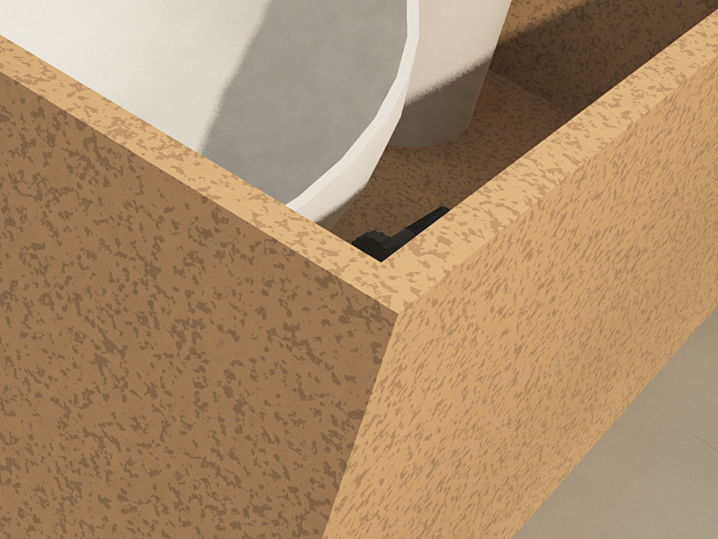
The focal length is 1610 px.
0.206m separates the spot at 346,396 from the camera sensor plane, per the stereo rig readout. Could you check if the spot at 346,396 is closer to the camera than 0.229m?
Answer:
Yes.
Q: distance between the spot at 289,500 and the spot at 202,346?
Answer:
0.024m.
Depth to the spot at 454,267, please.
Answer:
0.207m.
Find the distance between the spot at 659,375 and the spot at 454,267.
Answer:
0.219m.
